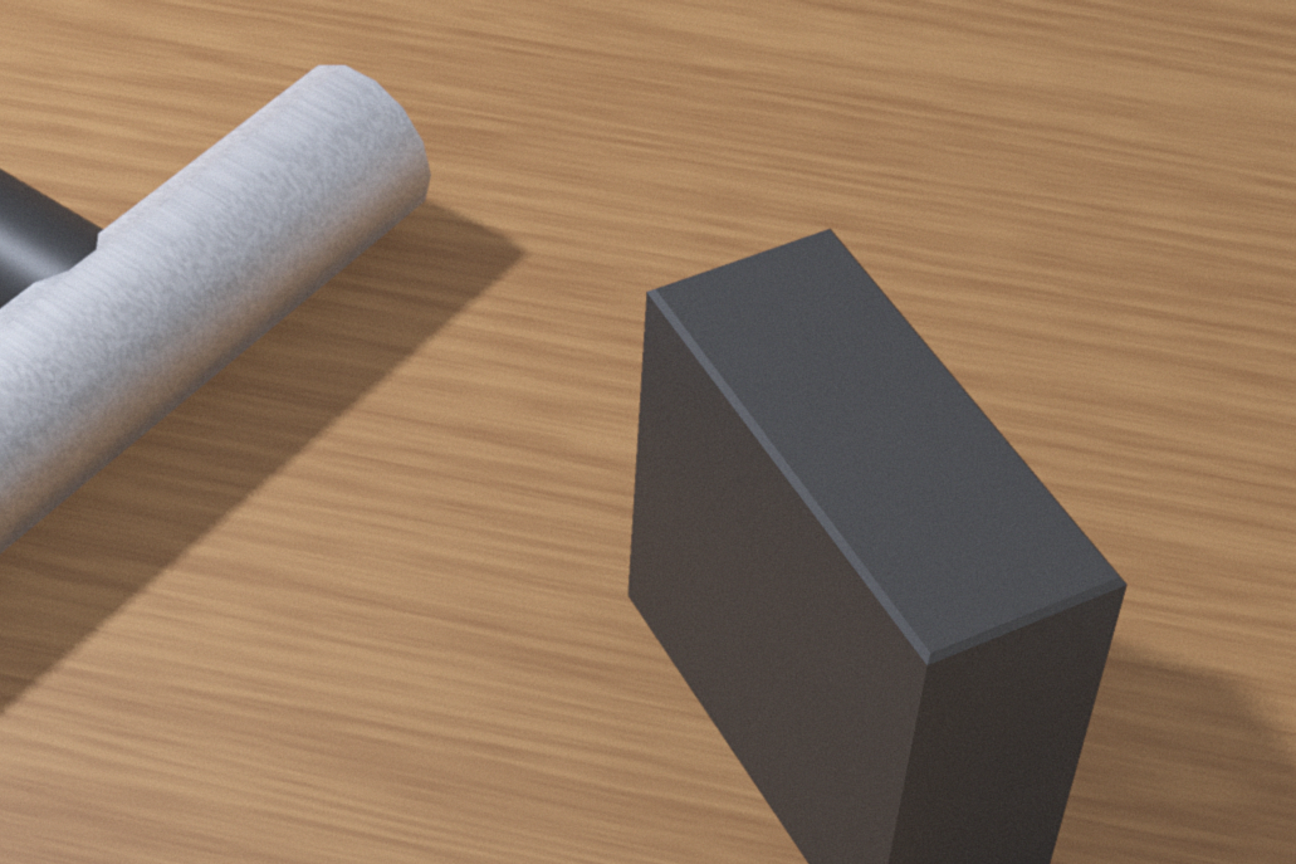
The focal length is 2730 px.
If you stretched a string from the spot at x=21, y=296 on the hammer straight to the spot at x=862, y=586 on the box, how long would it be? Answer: 13.9cm
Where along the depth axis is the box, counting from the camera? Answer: 30.5cm
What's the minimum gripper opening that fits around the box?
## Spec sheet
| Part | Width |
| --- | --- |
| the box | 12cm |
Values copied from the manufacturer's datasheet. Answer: 12cm
